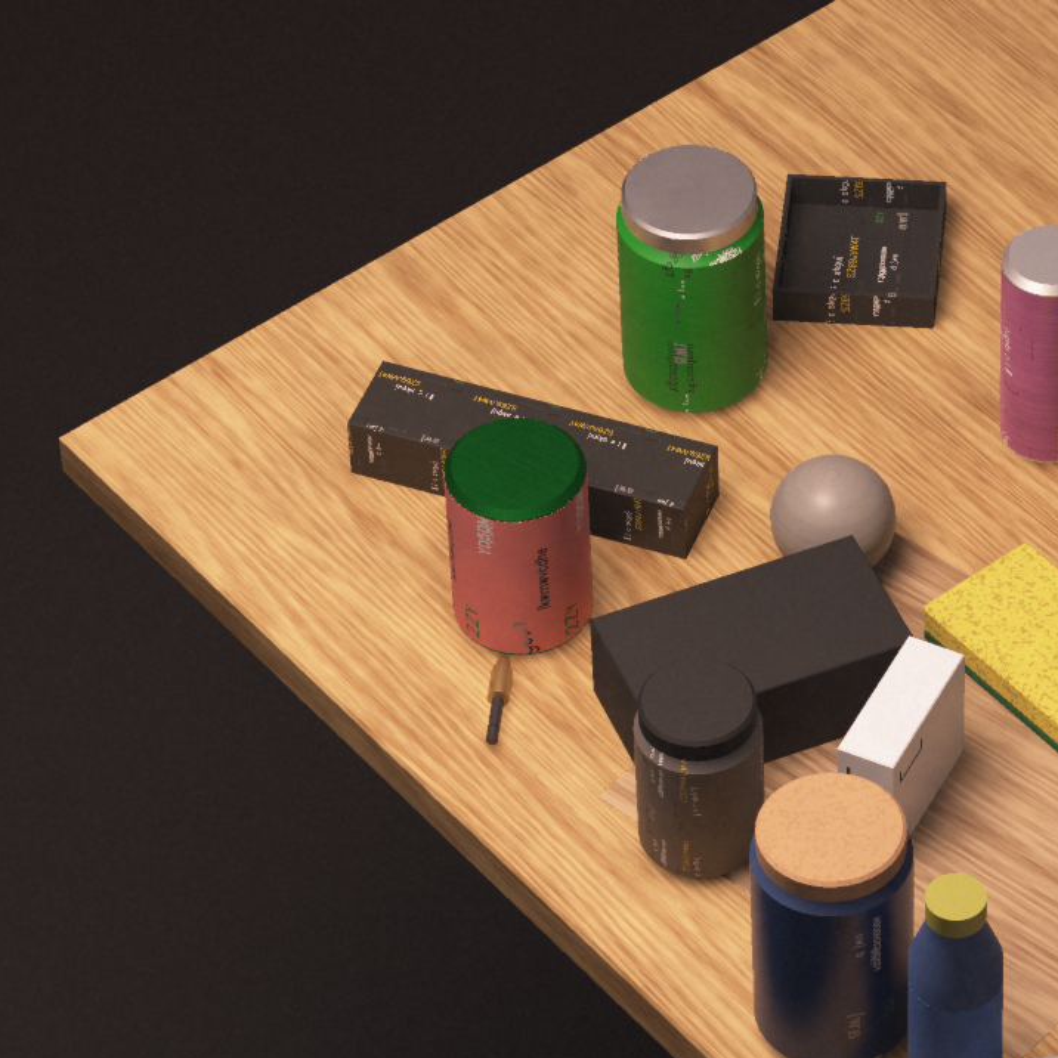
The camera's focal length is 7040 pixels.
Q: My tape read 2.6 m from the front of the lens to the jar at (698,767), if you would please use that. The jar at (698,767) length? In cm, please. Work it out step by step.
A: Distance ≈ 260.0 cm (from the question)
Endpoints: (696, 658), (702, 876)
Apparent span = √((702 - 696)² + (876 - 658)²) = 218 px
Actual span = distance × apparent span / focal length = 260.0 × 218 / 7040 = 8.1 cm
